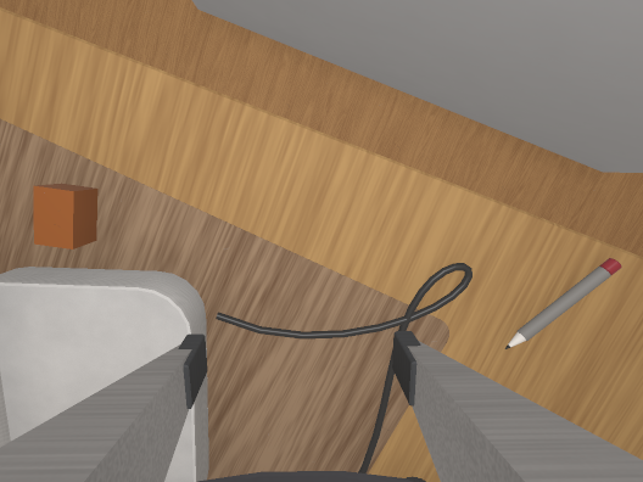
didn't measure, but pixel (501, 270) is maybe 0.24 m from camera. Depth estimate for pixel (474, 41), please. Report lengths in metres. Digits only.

0.629

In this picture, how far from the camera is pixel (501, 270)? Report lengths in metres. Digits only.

0.325

